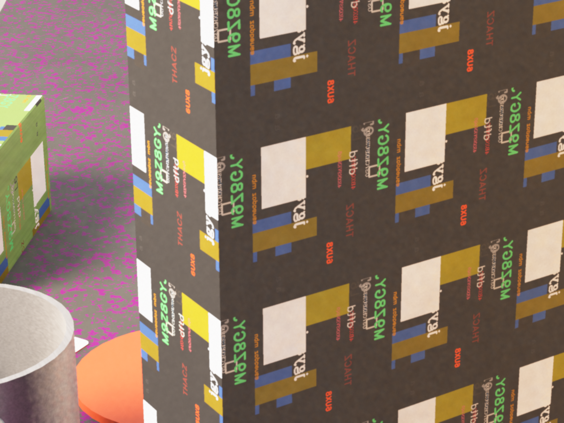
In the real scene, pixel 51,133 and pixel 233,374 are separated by 60.3 cm, point to point.
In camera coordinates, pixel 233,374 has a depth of 50.6 cm.
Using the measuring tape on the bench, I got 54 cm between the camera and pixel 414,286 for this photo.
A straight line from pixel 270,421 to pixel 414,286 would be 6.6 cm long.
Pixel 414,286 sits 54 cm from the camera.
